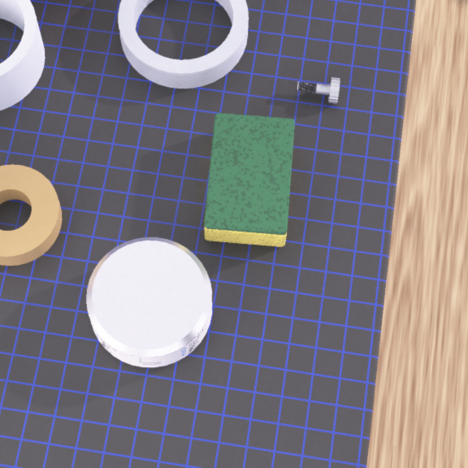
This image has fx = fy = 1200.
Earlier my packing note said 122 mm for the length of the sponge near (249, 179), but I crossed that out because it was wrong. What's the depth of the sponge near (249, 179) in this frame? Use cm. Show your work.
Actual span ≈ 9.3 cm
Edges: (244, 243), (254, 115)
Span in the image = √((254 - 244)² + (243 - 115)²) = 128 px
Depth = focal length × actual span / span in the image = 1200 × 9.3 / 128 = 87.2 cm
